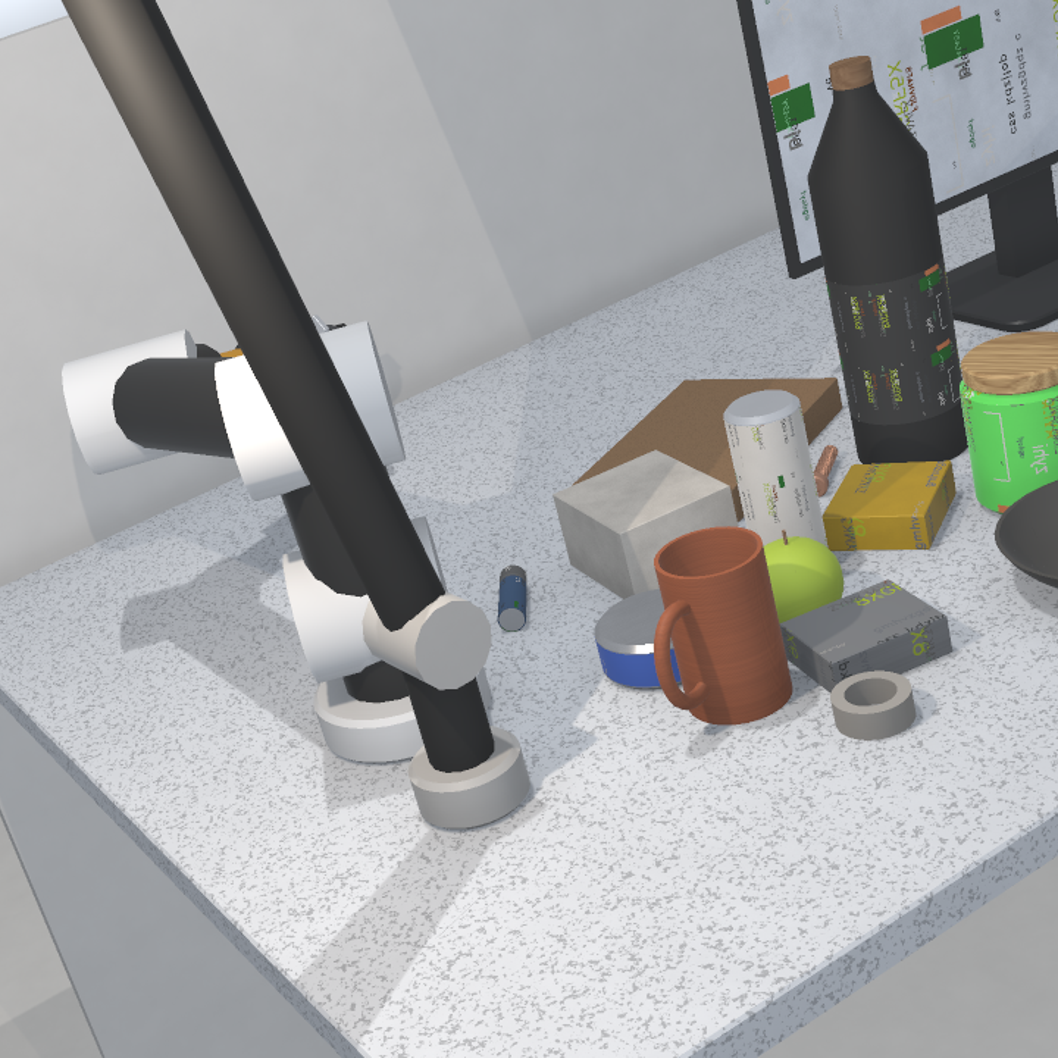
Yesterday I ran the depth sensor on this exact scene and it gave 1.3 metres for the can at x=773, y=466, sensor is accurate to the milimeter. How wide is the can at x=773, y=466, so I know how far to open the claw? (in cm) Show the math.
Distance = 130.0 cm (your figure)
Opposite edges: (737, 480), (811, 465)
Apparent size = √((811 − 737)² + (480 − 465)²) = 76 px
Focal length ≈ 1860 px
Physical size = distance × apparent size / focal length = 130.0 × 76 / 1860 = 5.3 cm
